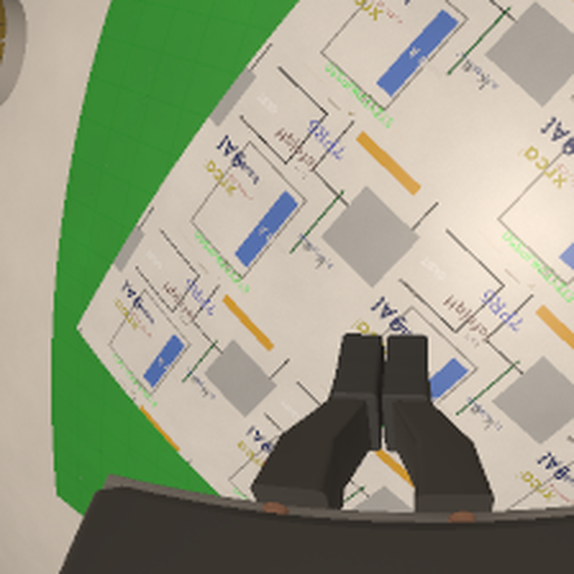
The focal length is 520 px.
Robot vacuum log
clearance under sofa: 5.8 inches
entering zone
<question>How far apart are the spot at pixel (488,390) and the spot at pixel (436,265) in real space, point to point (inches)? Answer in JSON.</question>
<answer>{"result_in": 1.9}</answer>
